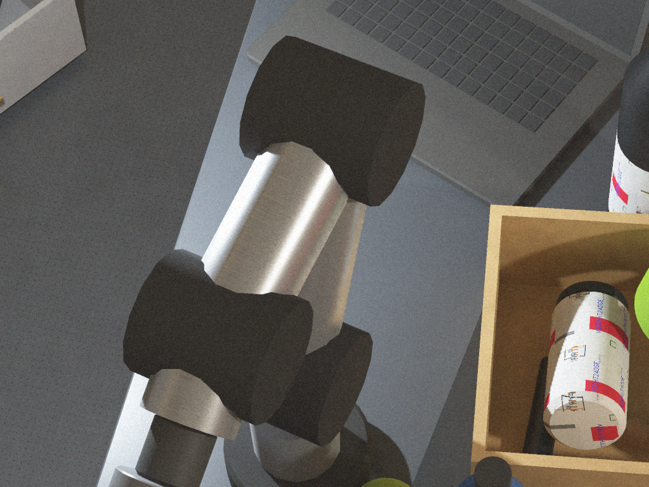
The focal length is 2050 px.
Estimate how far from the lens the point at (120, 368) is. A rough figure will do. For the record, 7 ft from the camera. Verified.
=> 7 ft
